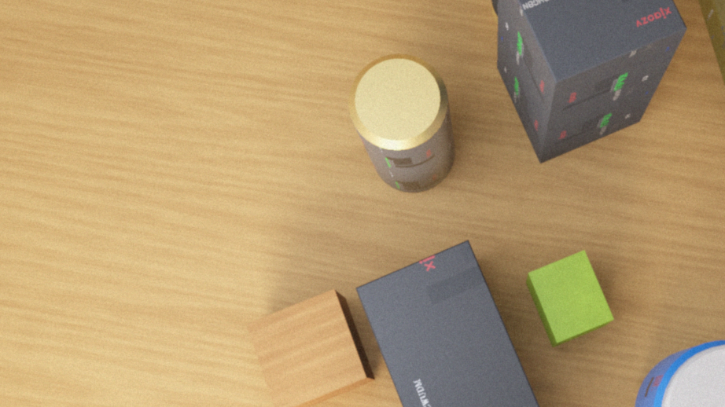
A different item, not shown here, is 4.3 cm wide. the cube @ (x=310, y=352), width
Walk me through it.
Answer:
Depth ≈ 66.6 cm
Opposite edges: (262, 369), (359, 334)
Apparent size = sqrt((359 - 262)^2 + (369 - 334)^2) = 103 px
Focal length ≈ 1160 px
Physical size = depth * apparent size / focal length = 66.6 * 103 / 1160 = 5.9 cm
